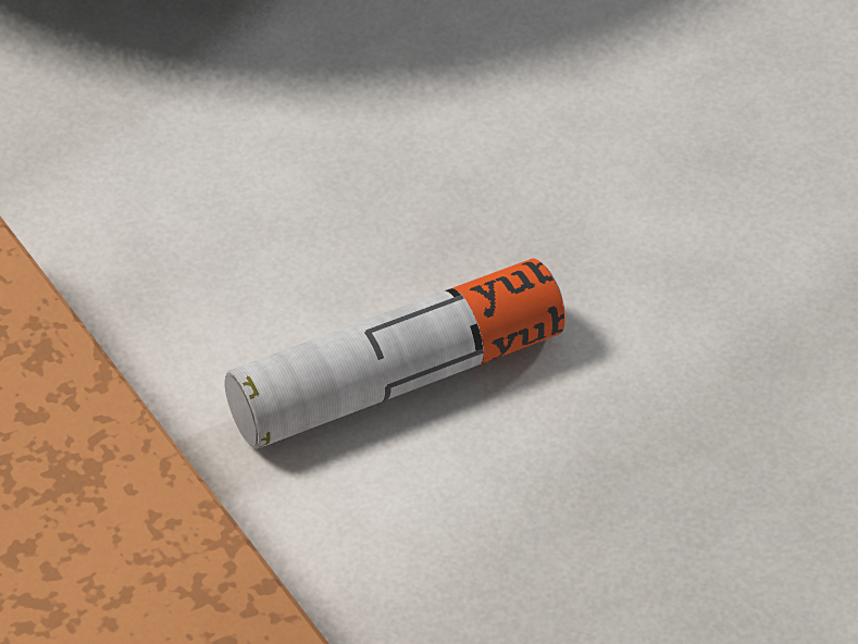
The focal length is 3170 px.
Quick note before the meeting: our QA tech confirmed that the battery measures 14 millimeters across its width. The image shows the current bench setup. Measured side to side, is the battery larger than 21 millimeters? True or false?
False
